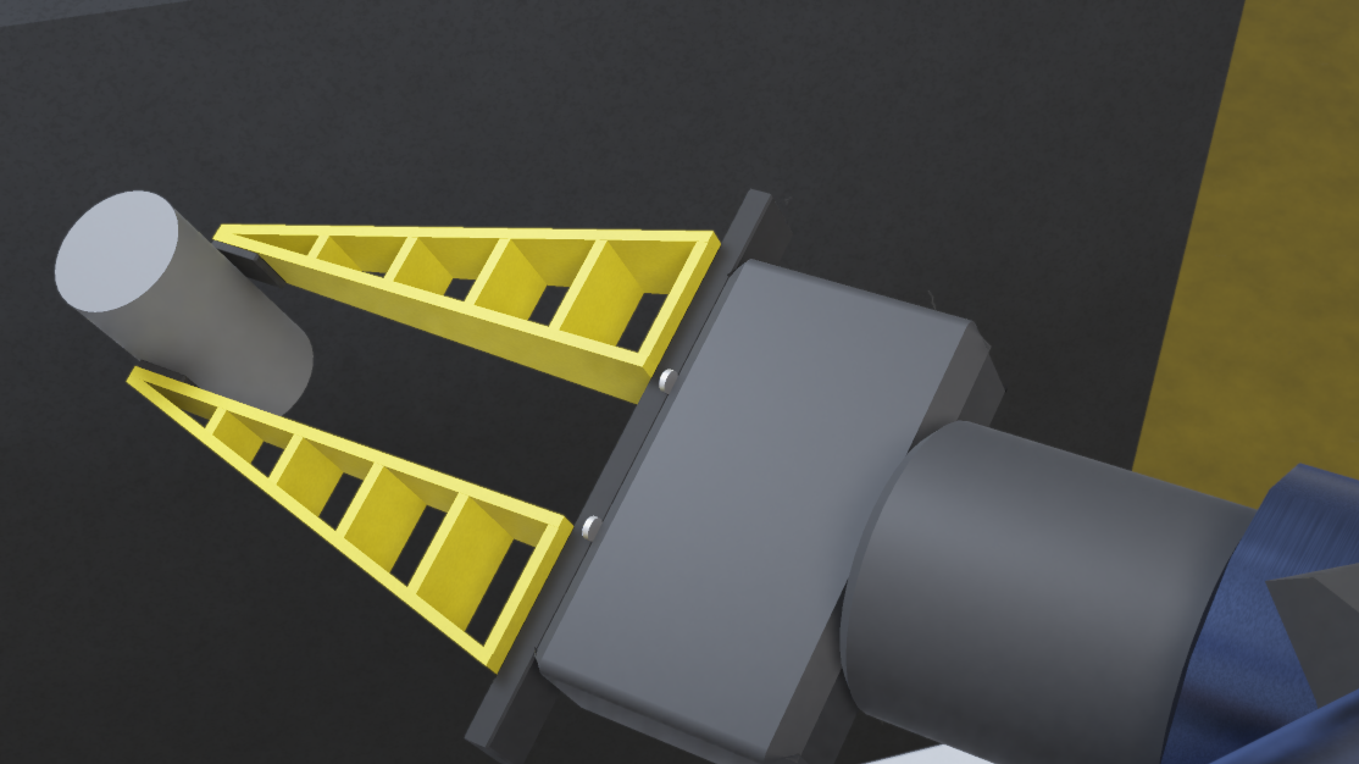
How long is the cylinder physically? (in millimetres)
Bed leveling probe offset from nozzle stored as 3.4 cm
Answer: 65
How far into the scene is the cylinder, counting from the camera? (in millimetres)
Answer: 433
